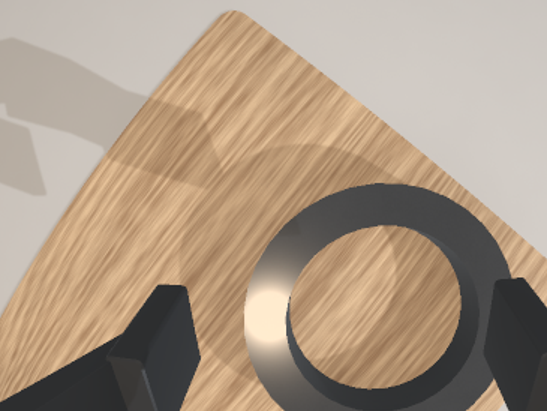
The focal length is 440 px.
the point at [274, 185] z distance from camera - 7 in
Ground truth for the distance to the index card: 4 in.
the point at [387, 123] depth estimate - 7 in
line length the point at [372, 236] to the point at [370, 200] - 1 in
